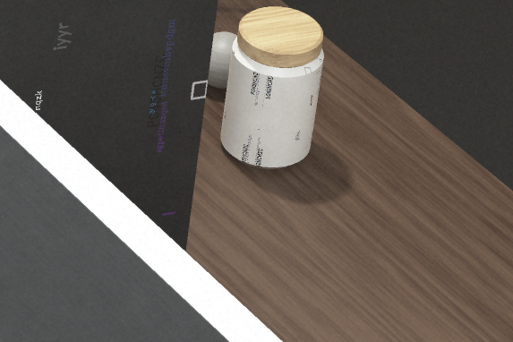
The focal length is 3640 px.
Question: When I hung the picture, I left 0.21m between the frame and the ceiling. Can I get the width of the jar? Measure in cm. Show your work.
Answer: Depth ≈ 264.6 cm
Edges: (228, 81), (318, 94)
Size in pixels = sqrt((318 - 228)^2 + (94 - 81)^2) = 91 px
Real size = depth * size in pixels / focal length = 264.6 * 91 / 3640 = 6.6 cm
